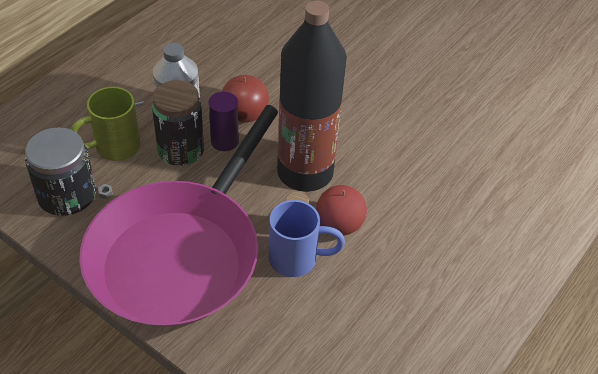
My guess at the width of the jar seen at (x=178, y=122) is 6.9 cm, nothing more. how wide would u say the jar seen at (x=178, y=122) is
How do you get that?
Distance ≈ 122.5 cm
Endpoints: (154, 124), (202, 121)
Size in pixels = √((202 - 154)² + (124 - 121)²) = 48 px
Focal length ≈ 830 px
Physical size = distance × size in pixels / focal length = 122.5 × 48 / 830 = 7.1 cm
